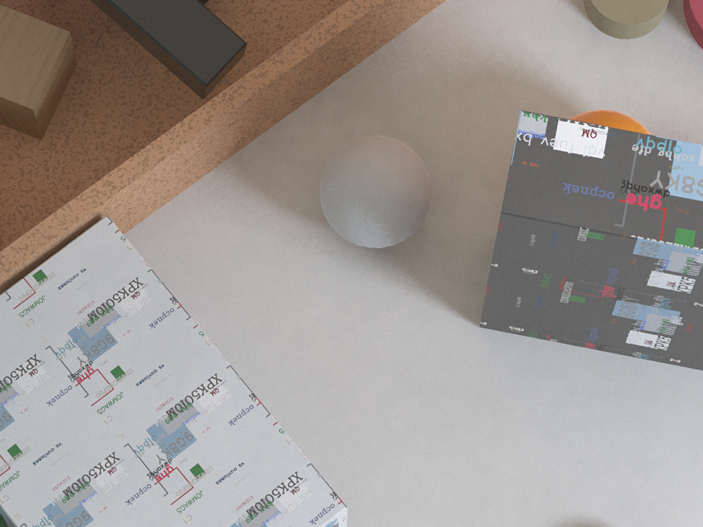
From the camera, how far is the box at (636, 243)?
1.55 meters
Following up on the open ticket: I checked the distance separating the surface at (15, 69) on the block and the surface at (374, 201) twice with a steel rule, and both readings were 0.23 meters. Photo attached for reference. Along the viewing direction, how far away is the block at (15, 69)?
1.75 meters
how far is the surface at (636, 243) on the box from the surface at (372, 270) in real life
0.26 meters
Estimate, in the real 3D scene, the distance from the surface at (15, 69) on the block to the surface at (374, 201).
0.23 meters
